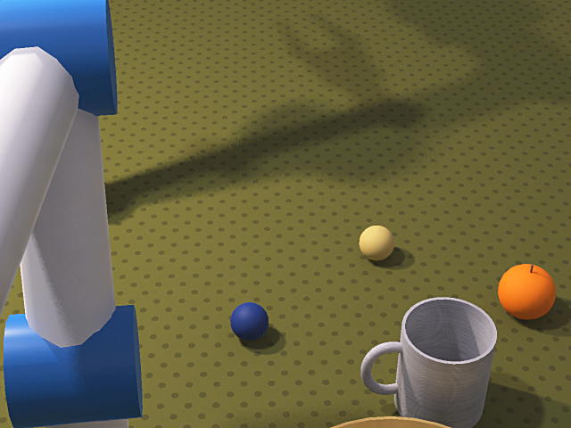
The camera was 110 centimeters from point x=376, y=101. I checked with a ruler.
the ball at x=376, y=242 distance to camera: 87.3 centimeters.
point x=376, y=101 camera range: 110 centimeters.
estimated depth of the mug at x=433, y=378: 70.7 centimeters.
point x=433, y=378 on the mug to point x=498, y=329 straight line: 14 centimeters.
